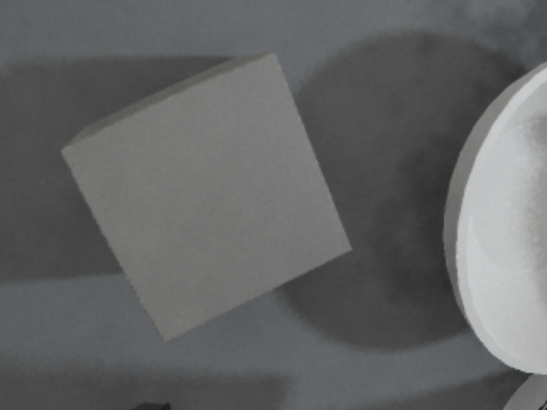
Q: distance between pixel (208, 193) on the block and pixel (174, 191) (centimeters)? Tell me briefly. Between pixel (208, 193) on the block and pixel (174, 191), the distance is 0.7 cm.
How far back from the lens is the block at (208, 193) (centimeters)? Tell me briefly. Along the camera's viewing axis, the block at (208, 193) is 10.7 cm out.
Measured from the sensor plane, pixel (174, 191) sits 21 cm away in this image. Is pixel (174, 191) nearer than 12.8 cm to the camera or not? nope
